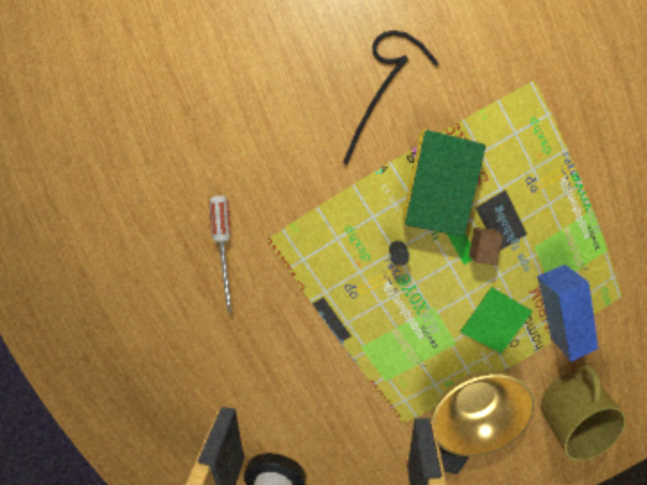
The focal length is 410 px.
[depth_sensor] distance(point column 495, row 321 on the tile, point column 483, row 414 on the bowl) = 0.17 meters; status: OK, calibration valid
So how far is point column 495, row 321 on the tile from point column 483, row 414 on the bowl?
0.17 meters.
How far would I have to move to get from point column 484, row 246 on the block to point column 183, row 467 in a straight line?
About 0.668 meters.
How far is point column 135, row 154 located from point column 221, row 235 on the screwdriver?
About 0.173 meters.
